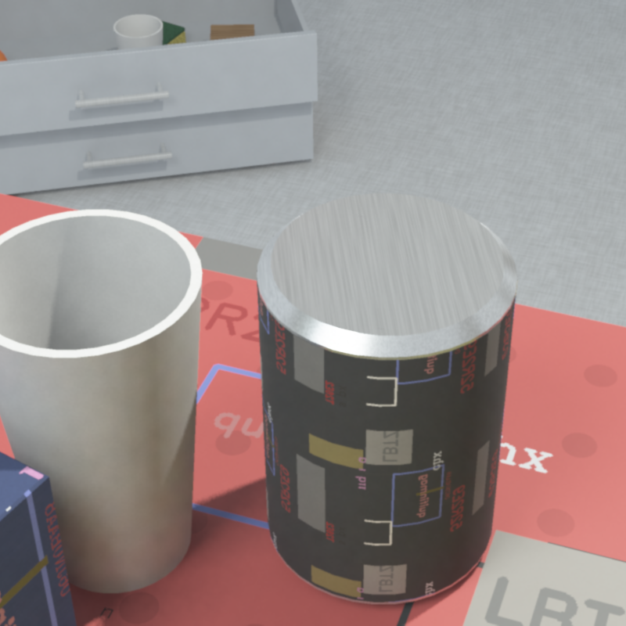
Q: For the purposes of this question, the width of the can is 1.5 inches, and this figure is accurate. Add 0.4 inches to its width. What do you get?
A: 1.9 inches
